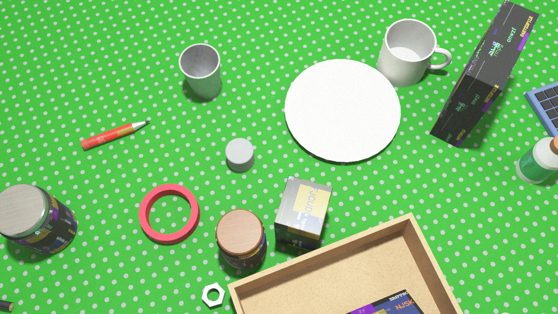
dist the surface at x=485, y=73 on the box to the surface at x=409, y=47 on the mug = 26.7 cm
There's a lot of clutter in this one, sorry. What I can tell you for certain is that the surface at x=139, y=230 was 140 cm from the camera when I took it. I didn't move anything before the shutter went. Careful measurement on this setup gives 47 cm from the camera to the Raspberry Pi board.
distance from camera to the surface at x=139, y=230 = 140 cm
